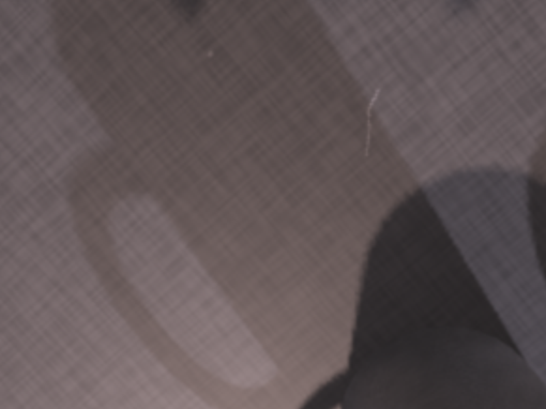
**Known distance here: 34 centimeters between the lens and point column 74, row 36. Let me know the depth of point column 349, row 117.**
34.5 centimeters

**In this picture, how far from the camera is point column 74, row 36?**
34 centimeters

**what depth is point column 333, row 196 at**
34.9 centimeters

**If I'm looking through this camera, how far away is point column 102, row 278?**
35.3 centimeters

